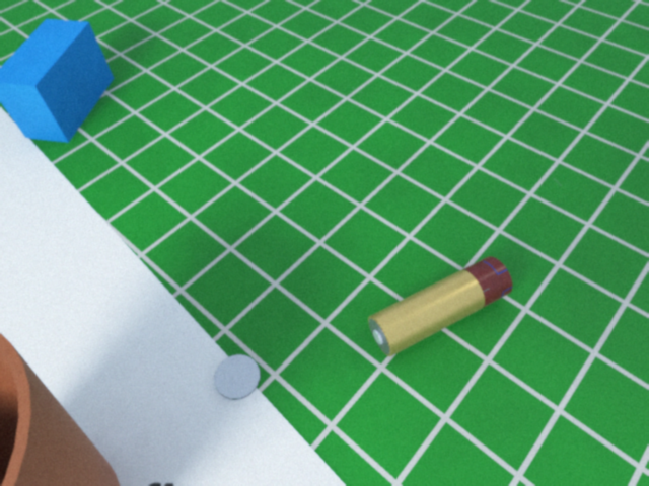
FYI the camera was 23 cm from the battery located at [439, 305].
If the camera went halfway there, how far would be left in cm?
11.5

